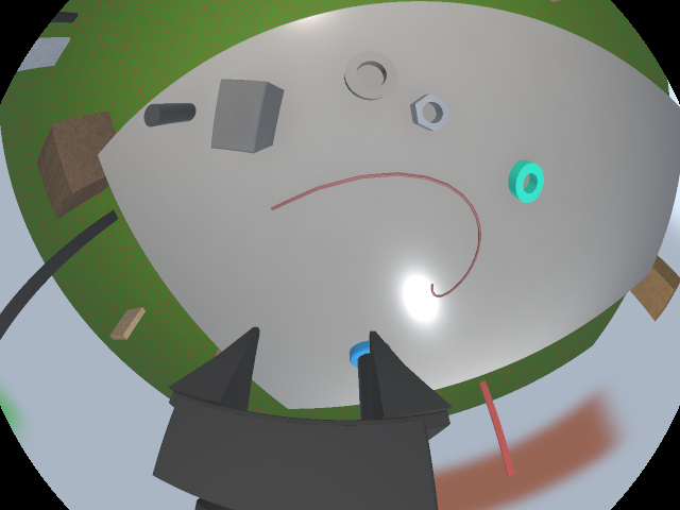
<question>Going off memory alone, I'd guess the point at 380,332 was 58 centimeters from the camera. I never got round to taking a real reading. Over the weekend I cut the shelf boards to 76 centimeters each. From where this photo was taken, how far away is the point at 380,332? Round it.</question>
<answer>Around 43 centimeters</answer>
